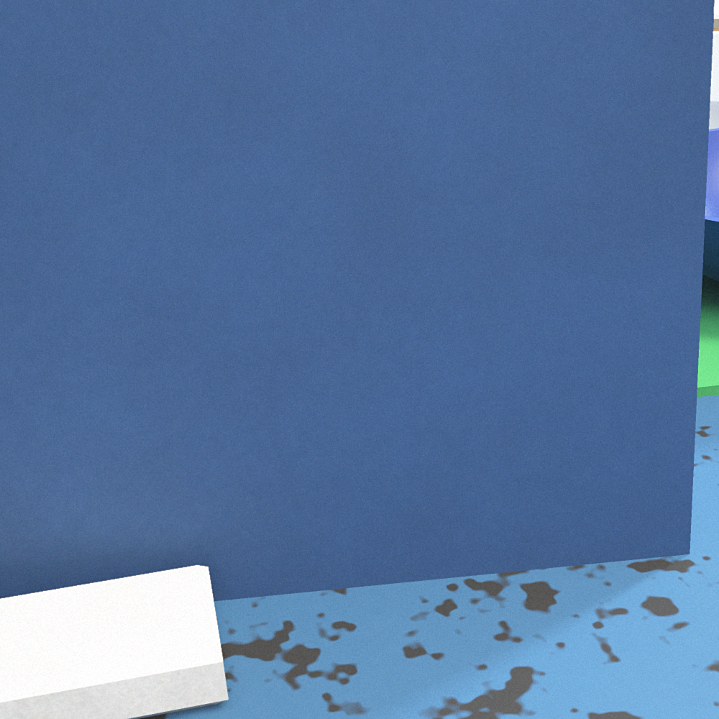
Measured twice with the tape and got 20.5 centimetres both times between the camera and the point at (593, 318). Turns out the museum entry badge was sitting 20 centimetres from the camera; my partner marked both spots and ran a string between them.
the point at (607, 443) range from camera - 21.5 centimetres
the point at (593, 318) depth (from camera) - 20.5 centimetres
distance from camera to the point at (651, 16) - 18.6 centimetres
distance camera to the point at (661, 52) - 18.8 centimetres
